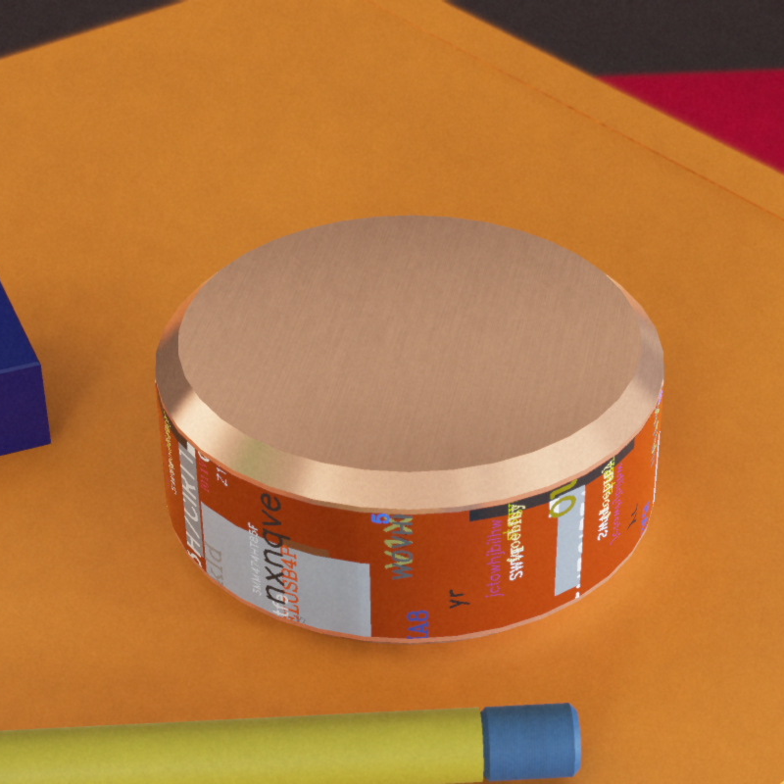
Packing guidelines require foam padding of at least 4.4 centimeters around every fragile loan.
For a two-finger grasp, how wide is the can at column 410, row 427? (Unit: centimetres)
8.1 centimeters

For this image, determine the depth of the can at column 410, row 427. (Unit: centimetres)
31.9 centimeters

